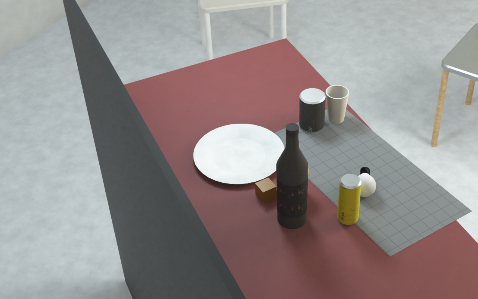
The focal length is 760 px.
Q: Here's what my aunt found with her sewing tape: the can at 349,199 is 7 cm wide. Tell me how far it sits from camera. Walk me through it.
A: Real size = 7.0 cm, as given
Endpoints: (338, 198), (359, 200)
Size in pixels = sqrt((359 - 338)^2 + (200 - 198)^2) = 21 px
Depth = focal length * real size / size in pixels = 760 * 7.0 / 21 = 253.3 cm
